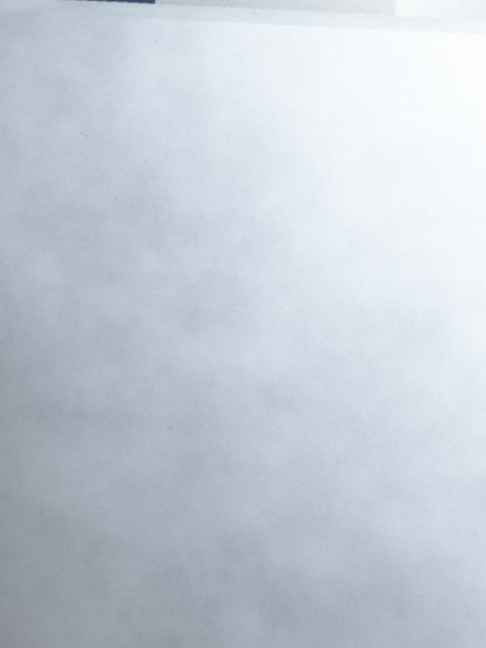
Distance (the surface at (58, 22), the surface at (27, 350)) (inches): 5
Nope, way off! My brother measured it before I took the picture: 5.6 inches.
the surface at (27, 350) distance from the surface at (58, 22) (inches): 5.6
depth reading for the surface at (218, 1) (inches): 46.8
